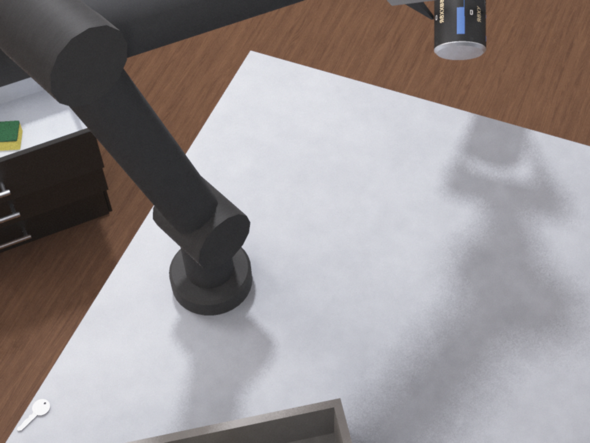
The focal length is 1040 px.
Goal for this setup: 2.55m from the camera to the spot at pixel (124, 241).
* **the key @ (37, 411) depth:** 1.35m
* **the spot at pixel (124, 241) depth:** 2.59m
